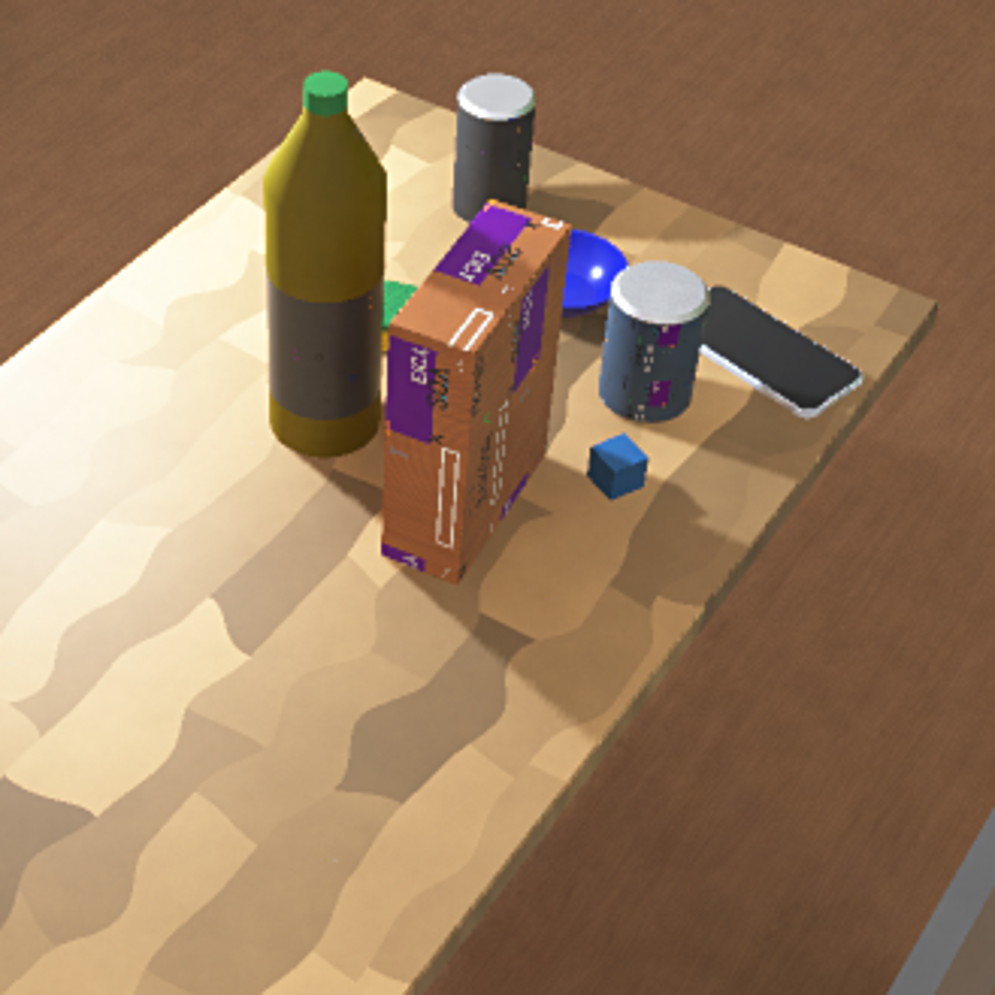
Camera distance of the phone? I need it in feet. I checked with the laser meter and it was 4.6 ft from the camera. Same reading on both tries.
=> That's 4.6 ft.
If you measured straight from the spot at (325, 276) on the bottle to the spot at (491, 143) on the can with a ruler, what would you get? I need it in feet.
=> It comes to 1 ft.
